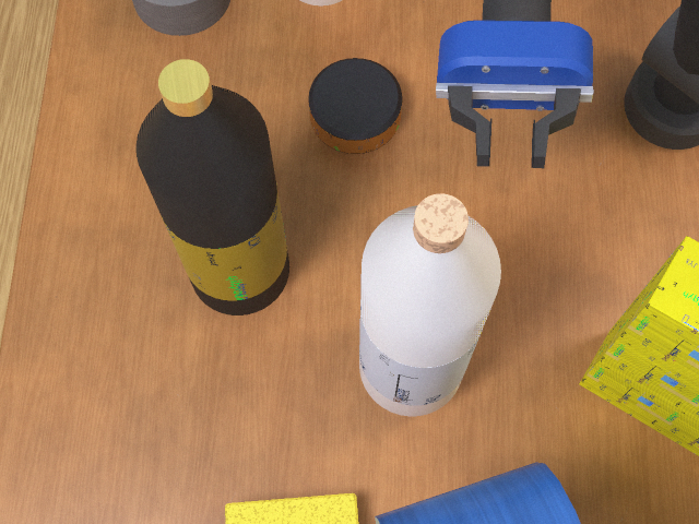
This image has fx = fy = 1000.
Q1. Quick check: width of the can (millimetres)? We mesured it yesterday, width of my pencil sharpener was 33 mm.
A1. roughly 82 mm

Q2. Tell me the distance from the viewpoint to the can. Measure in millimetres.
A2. 897 mm, roughly.

